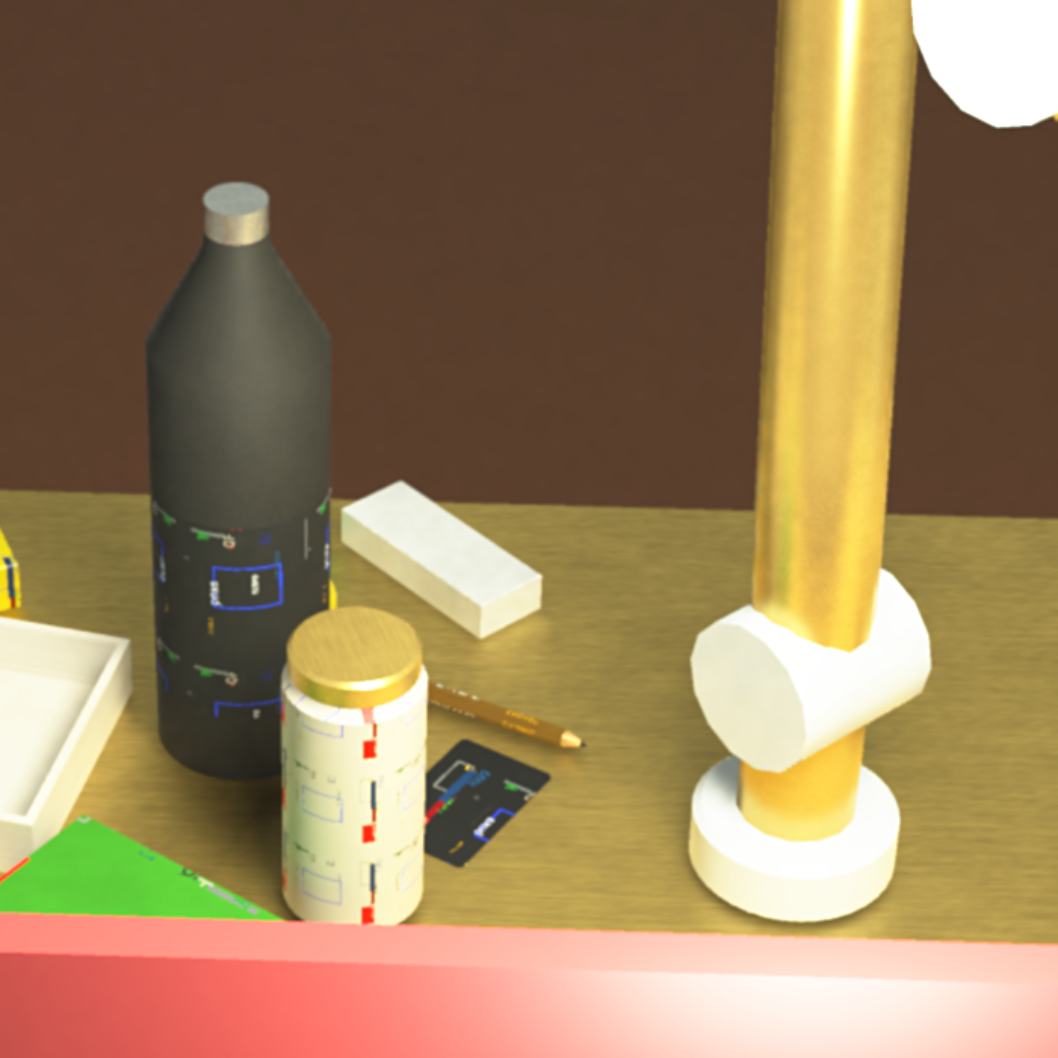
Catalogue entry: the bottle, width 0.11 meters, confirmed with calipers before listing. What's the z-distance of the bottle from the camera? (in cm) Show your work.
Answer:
Real size = 11.0 cm (your figure)
Edge pixels: (150, 482), (330, 482)
Apparent size = 330 - 150 = 180 px
Focal length ~ 3530 px
Depth = focal length * real size / apparent size = 3530 * 11.0 / 180 = 215.7 cm
